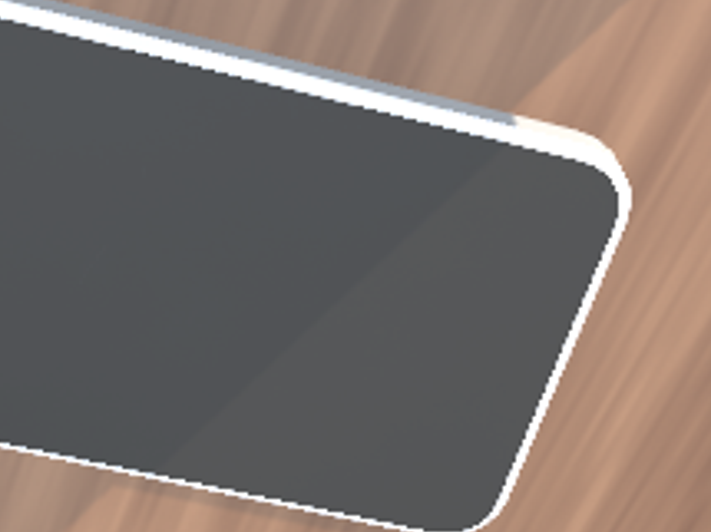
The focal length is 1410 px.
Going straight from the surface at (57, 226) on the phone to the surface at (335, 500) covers 6.8 cm.
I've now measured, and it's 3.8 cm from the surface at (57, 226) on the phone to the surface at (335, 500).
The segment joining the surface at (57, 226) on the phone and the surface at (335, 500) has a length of 3.8 cm.
